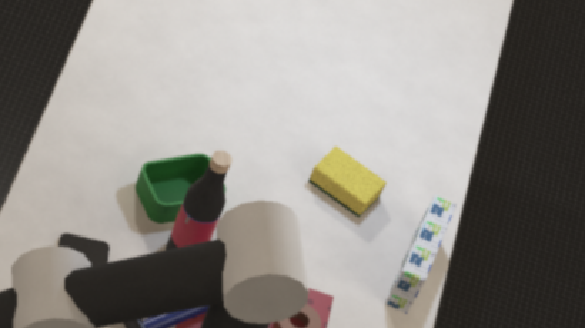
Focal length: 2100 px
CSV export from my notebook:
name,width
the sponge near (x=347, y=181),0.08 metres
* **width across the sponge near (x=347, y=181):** 0.08 metres
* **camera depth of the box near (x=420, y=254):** 3.41 metres
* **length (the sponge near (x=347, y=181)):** 0.11 metres
